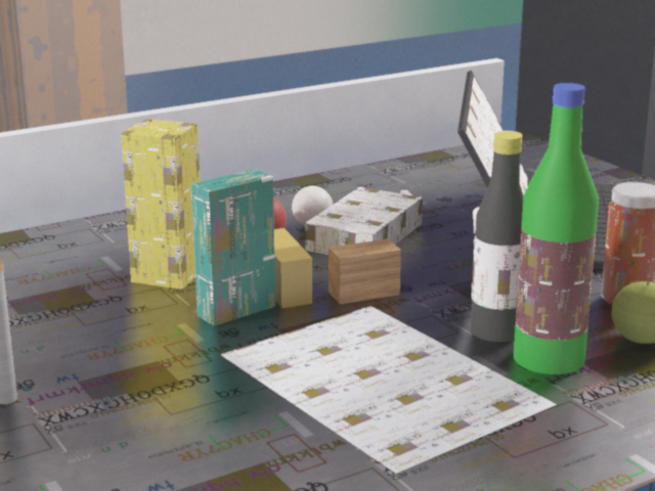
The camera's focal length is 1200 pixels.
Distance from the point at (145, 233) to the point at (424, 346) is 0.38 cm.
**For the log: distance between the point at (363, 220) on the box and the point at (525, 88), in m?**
~2.23 metres

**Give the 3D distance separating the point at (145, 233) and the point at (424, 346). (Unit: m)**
It looks closer to 0.38 metres, so I'd double-check that 0.38 cm.

